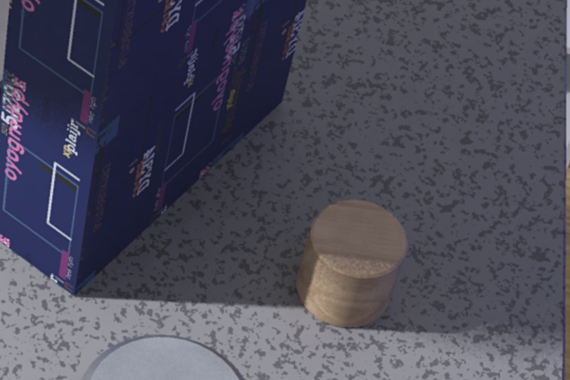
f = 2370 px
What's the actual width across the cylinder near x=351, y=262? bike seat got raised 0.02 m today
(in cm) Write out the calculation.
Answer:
Distance ~ 110.1 cm
Edge pixels: (305, 247), (397, 278)
Size in pixels = sqrt((397 - 305)**2 + (278 - 247)**2) = 97 px
Actual size = distance * size in pixels / focal length = 110.1 * 97 / 2370 = 4.5 cm
